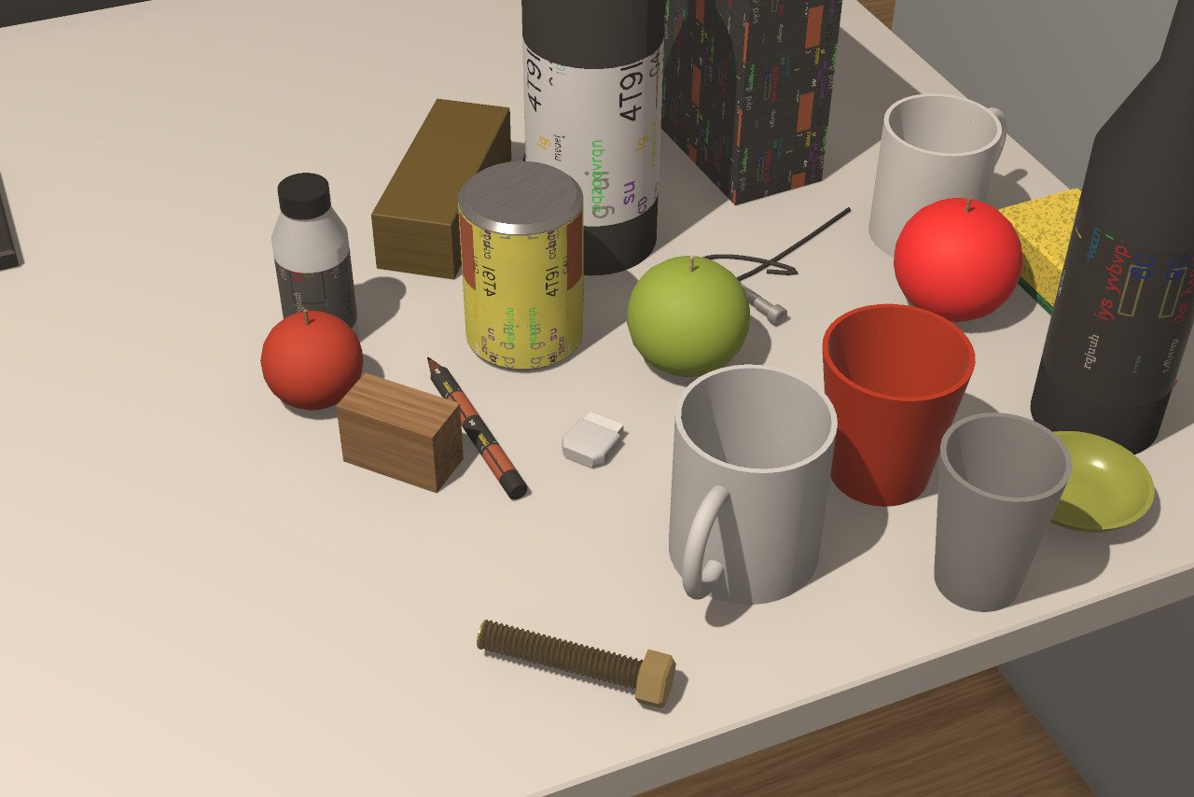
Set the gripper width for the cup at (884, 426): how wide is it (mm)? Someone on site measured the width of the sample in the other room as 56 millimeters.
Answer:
73 millimeters
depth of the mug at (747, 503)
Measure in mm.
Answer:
823 millimeters
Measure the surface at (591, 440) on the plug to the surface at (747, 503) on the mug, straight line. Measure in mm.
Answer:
154 millimeters
